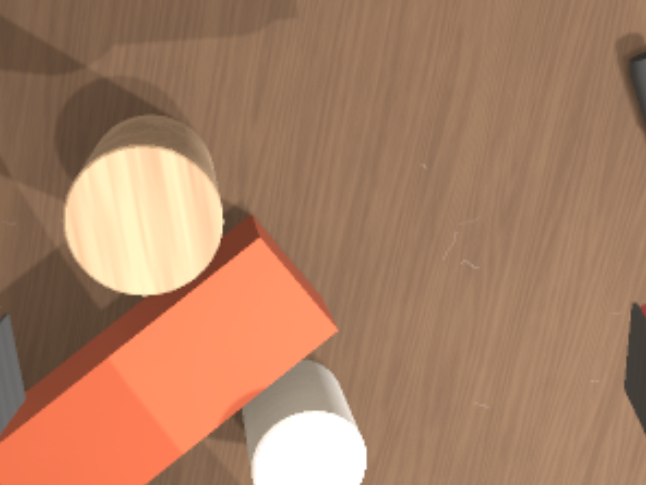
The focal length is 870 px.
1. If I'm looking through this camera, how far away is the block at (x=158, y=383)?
325 millimetres
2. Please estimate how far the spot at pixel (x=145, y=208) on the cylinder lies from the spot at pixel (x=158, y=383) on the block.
86 millimetres
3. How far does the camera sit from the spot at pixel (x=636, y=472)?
416 millimetres
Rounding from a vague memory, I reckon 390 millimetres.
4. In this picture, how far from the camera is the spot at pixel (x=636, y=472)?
416 millimetres
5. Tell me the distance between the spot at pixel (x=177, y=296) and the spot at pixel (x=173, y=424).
49 millimetres
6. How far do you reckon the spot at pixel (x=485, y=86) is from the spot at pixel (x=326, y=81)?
67 millimetres
